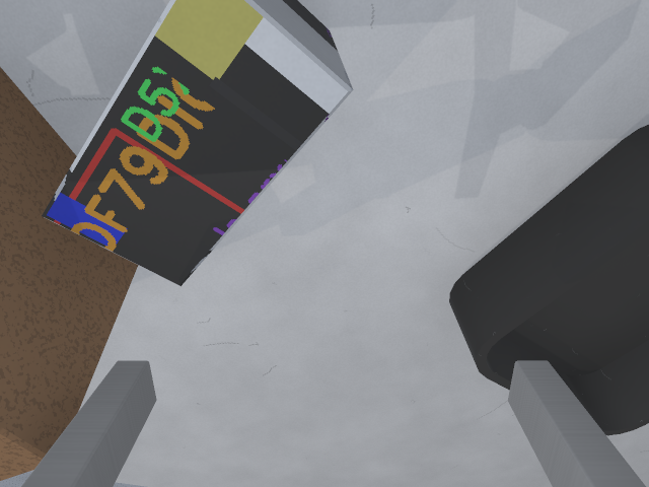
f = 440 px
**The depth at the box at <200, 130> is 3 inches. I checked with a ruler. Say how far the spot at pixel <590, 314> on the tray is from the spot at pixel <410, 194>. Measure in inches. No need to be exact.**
4 inches

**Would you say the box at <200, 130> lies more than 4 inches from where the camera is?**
No

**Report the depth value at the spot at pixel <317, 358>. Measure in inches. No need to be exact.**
7 inches

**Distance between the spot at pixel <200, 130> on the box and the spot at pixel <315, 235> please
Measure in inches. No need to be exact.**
3 inches

